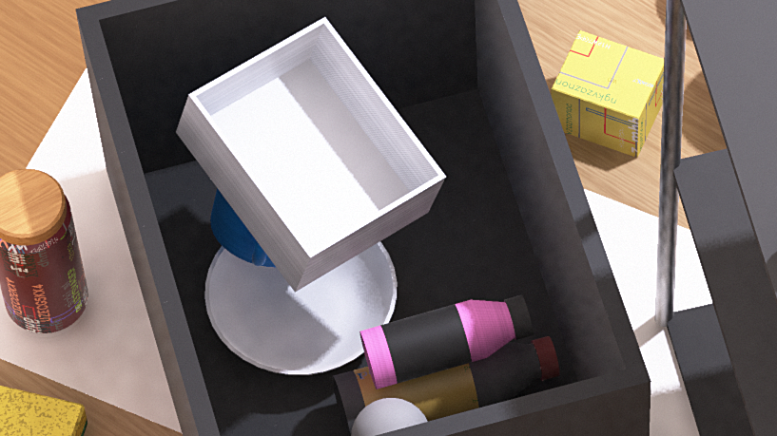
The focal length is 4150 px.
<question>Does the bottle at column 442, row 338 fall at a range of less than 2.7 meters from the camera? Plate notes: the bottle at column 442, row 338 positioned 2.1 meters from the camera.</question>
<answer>Yes.</answer>
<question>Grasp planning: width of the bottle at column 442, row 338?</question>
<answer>Approximately 0.03 meters.</answer>
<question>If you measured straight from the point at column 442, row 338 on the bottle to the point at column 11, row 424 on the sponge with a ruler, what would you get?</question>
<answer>Approximately 0.23 meters.</answer>
